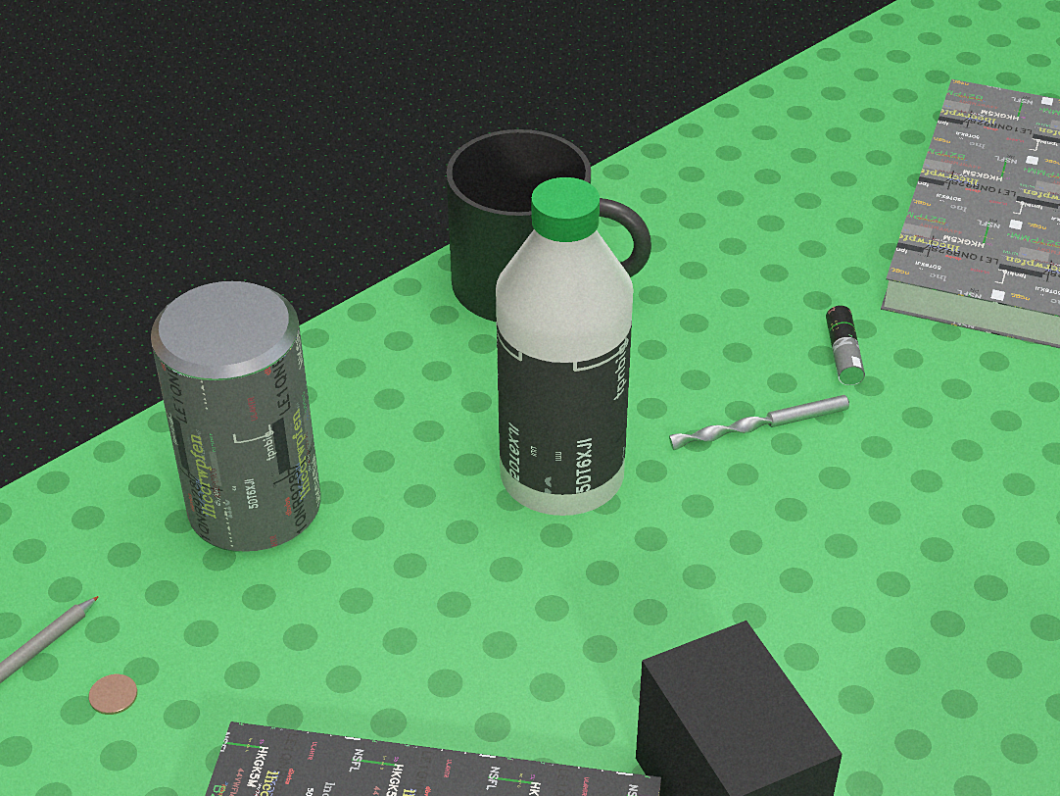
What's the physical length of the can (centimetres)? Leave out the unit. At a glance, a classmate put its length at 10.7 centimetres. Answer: 13.3
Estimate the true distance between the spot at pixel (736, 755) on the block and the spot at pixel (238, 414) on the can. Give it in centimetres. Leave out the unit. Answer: 26.9
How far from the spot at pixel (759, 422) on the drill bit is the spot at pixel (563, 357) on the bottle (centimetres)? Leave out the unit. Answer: 15.5
